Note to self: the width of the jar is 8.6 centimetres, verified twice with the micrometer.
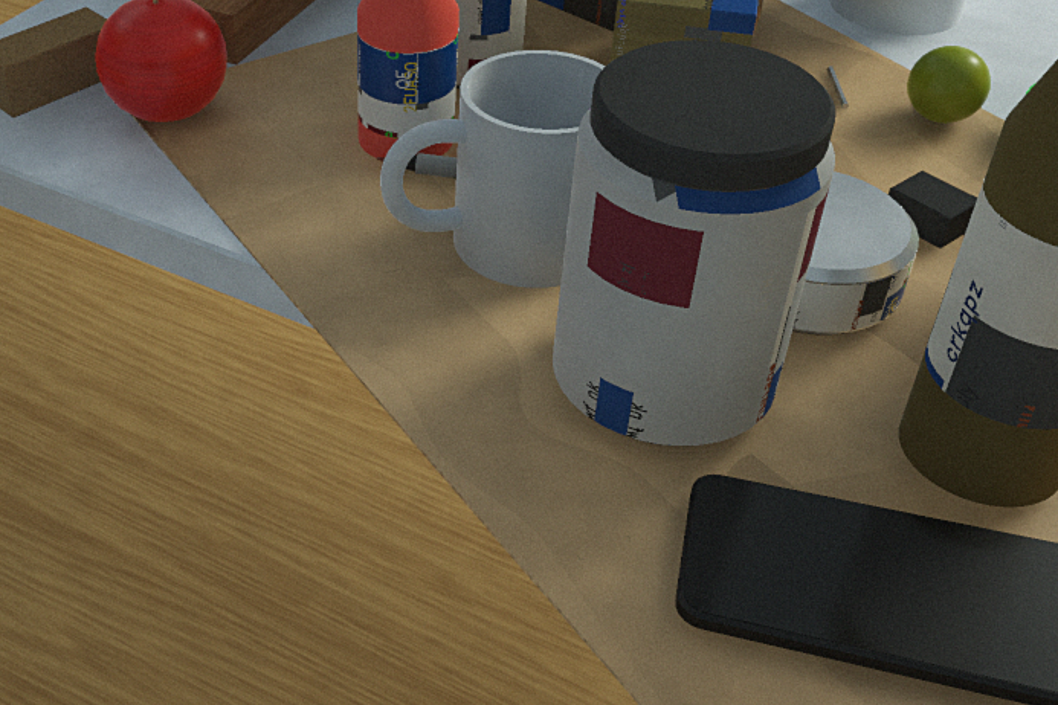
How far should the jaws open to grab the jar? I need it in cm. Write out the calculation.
True span = 8.6 cm (your figure)
So the width is 8.6 cm.
